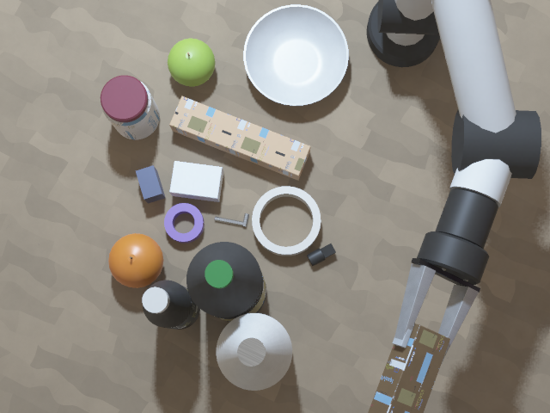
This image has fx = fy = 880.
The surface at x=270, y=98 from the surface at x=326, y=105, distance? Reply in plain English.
About 9 cm.

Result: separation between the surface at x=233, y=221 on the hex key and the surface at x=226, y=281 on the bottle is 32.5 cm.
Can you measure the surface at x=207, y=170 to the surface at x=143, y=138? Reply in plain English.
Straight line: 11.3 cm.

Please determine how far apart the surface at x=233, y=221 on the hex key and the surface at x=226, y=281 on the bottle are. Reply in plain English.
Straight line: 32.5 cm.

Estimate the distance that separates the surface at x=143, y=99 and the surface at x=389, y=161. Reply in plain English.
36.7 cm

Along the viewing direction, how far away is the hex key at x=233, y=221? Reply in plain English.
The depth is 127 cm.

